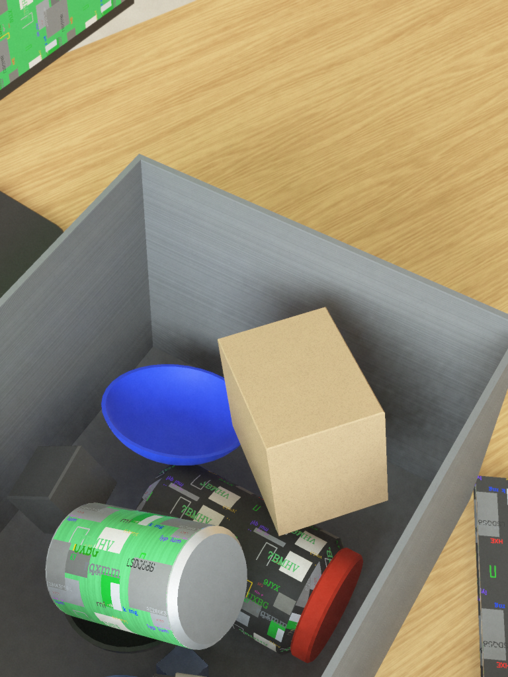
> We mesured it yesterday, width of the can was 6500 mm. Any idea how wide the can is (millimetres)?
Roughly 72 mm. The 6500 mm figure must have the wrong number or unit.
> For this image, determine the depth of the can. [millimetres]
676 mm.
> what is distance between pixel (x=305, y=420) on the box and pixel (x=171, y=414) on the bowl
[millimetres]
188 mm.
